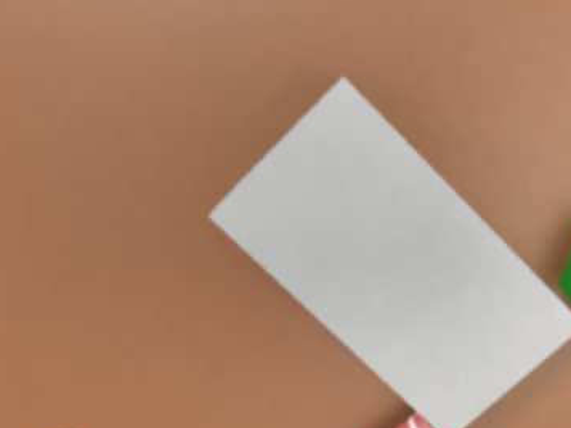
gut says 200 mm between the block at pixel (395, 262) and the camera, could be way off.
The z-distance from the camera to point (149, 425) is 198 mm.
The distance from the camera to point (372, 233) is 157 mm.
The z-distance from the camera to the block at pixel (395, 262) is 158 mm.
